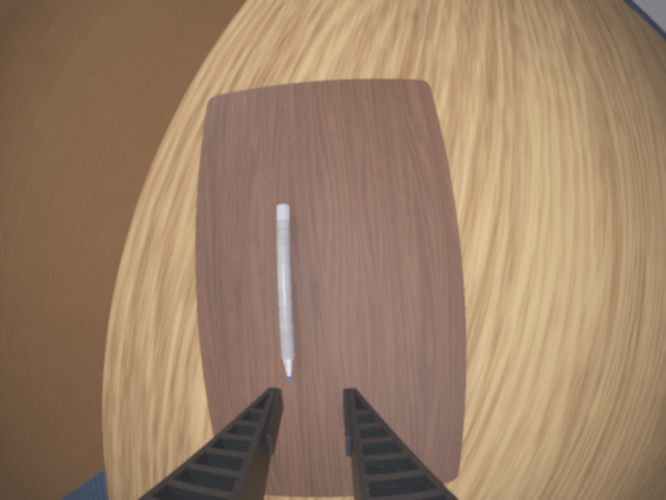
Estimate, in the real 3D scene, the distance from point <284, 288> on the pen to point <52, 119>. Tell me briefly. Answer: Straight-line distance, point <284, 288> on the pen to point <52, 119>: 530 millimeters.
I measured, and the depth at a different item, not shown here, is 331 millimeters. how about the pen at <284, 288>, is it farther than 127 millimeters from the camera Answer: yes
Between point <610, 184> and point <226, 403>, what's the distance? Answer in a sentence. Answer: In the real scene, point <610, 184> and point <226, 403> are separated by 436 millimeters, point to point.
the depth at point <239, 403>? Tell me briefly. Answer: Point <239, 403> has a depth from the camera of 194 millimeters.
